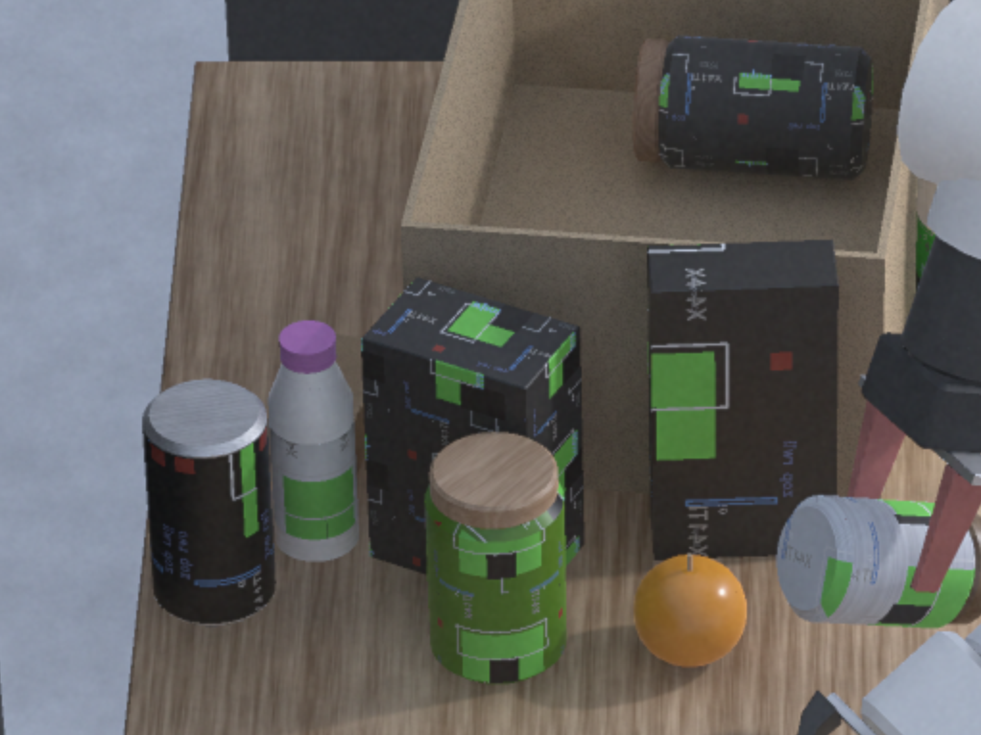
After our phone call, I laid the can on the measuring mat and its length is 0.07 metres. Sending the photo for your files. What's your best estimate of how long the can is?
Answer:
0.07 metres end to end.
